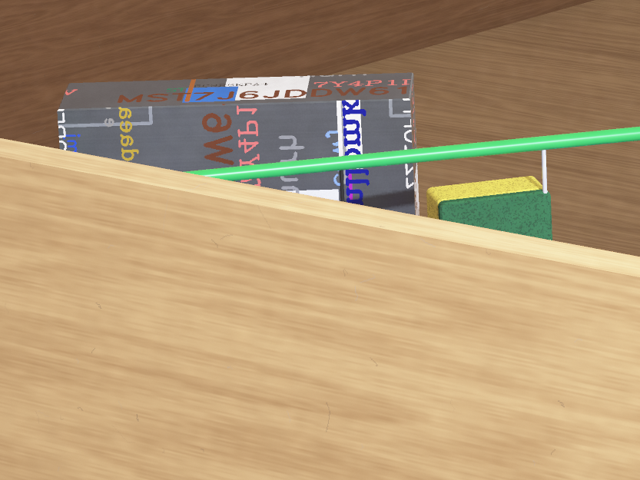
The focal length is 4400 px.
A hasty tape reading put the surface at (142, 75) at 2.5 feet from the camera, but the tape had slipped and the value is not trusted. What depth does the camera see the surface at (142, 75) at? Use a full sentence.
The range from the camera to the surface at (142, 75) is 20.6 feet.

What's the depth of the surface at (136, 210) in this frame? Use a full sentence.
Relative to the camera, the surface at (136, 210) sits at a depth of 5.7 feet.

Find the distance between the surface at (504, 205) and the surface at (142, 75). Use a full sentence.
Measured in 3D, the distance from the surface at (504, 205) to the surface at (142, 75) is 12.9 feet.

